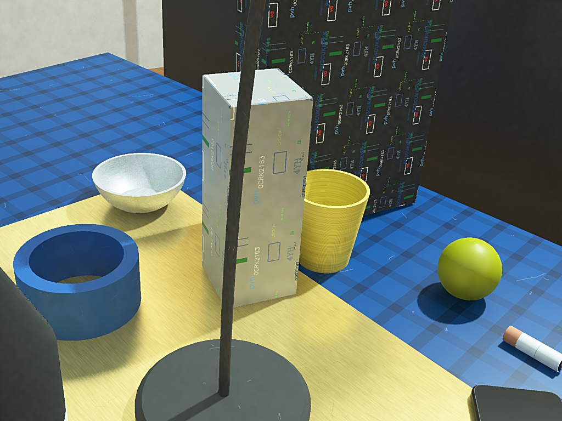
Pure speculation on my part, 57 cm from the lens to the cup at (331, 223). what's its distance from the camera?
Approximately 62.5 cm
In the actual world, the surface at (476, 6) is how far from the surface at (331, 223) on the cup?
Approximately 38 cm
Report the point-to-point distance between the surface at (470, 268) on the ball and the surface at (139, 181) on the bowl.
Approximately 36.9 cm
